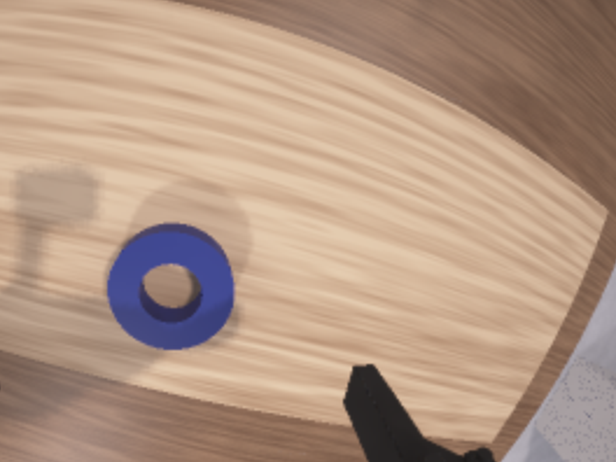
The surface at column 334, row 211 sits 8.9 inches from the camera.
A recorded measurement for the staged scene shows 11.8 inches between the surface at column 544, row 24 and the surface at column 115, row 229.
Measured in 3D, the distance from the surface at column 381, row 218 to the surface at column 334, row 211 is 1.1 inches.
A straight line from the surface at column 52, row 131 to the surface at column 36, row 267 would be 3 inches long.
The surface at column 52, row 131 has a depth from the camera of 7 inches.
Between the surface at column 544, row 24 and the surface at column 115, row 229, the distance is 11.8 inches.
